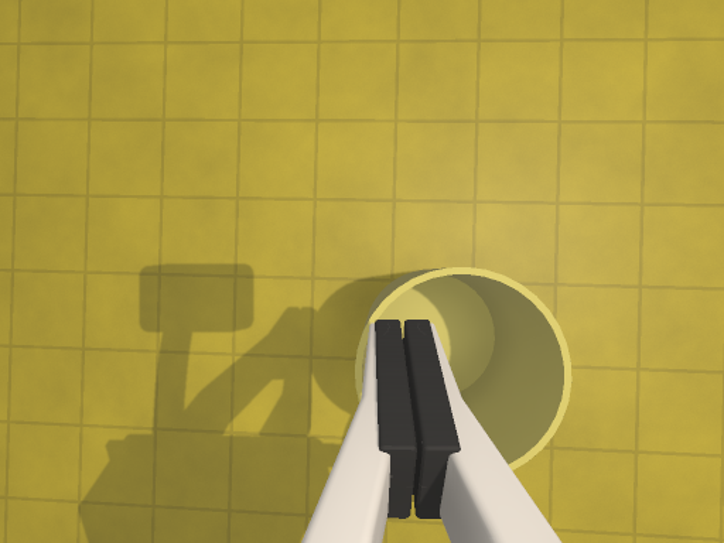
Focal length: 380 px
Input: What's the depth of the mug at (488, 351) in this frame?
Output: around 252 mm
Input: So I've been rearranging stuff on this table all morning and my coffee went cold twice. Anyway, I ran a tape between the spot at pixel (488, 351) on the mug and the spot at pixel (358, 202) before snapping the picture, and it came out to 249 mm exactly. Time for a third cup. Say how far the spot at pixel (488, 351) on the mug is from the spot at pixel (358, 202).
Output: 249 mm
